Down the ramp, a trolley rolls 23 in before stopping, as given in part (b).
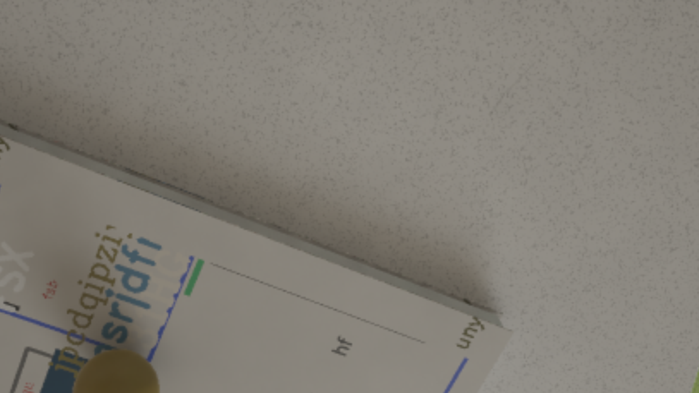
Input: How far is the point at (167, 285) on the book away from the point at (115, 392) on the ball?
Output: Looks like 1.7 in.
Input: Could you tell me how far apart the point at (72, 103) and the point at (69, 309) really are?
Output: Just about 3.1 in.
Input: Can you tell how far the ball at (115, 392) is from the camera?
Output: Around 9.4 in.
